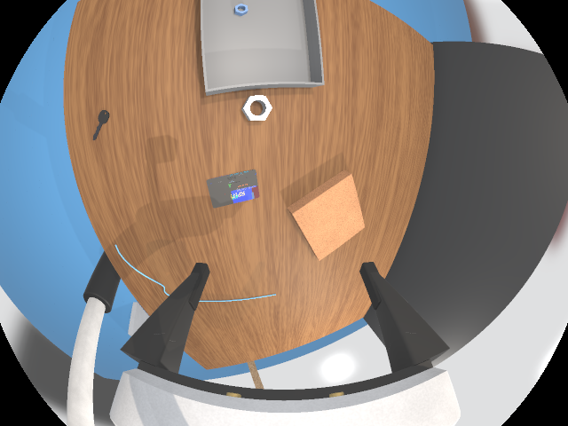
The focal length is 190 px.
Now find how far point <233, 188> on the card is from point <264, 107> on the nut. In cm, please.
approximately 14.4 cm
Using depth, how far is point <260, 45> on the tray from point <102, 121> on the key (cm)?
approximately 27.5 cm
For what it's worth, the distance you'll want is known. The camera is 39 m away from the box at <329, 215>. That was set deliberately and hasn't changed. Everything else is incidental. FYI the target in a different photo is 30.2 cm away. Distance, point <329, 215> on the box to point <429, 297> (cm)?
approximately 56.2 cm
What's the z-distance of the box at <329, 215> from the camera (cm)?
I think there's been a mix-up: it looks like 38.7 cm, not 39 m.
